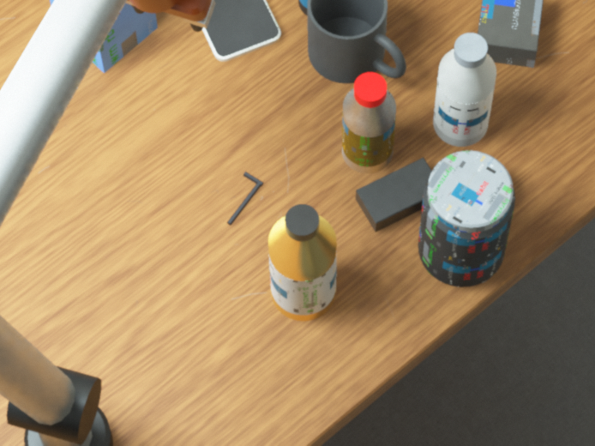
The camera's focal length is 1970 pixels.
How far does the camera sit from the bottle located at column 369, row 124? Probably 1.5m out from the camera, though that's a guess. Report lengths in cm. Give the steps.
Physical span: about 4.8 cm
Edges: (342, 122), (394, 122)
Span in the image = 394 - 342 = 52 px
Distance from the camera = focal length * physical span / span in the image = 1970 * 4.8 / 52 = 181.8 cm
